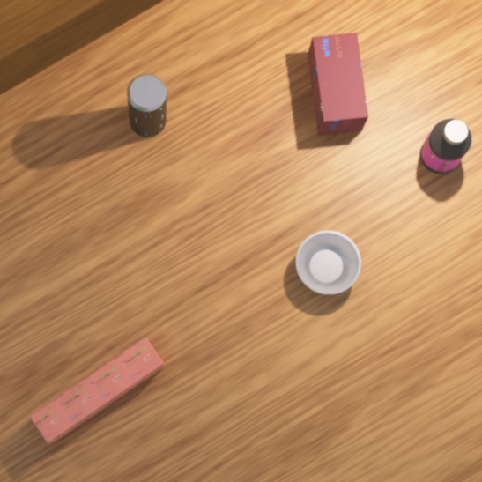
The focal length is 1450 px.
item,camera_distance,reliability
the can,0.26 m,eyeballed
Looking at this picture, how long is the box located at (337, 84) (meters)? It measures roughly 0.14 m.
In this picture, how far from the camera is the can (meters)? 1.93 m.
